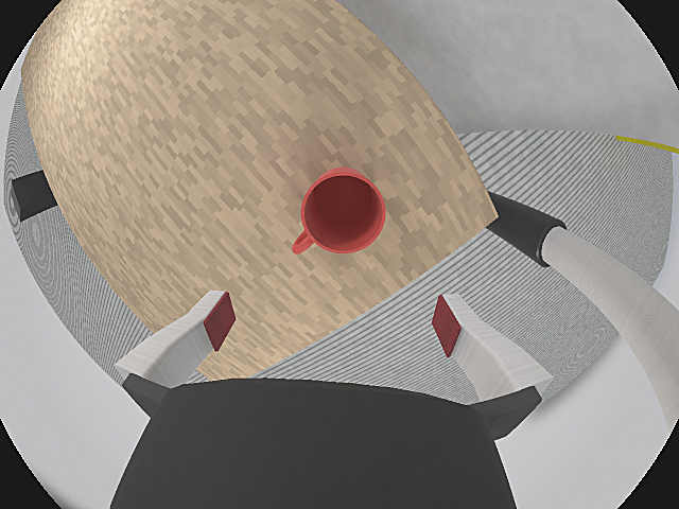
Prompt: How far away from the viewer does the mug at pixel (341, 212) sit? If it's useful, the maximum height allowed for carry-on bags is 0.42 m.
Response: 0.289 m

